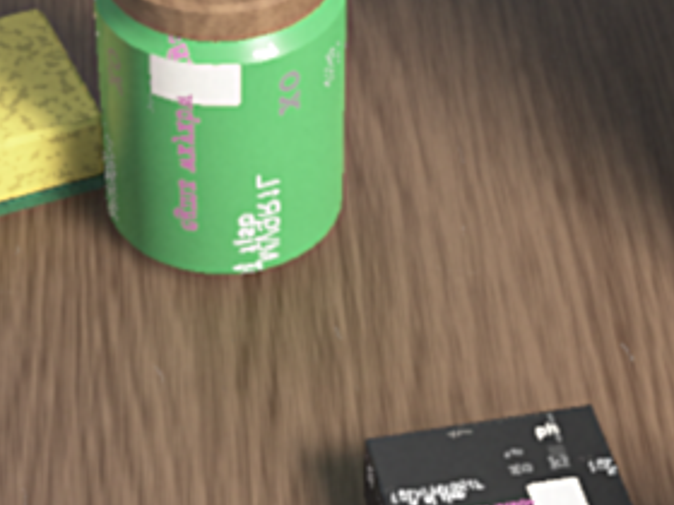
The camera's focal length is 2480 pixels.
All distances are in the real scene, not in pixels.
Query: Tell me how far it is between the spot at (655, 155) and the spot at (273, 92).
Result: 17.3 cm
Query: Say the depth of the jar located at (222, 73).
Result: 78.3 cm
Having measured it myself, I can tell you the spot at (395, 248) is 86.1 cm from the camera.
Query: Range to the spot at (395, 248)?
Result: 86.1 cm
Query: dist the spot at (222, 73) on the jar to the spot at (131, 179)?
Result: 6.6 cm
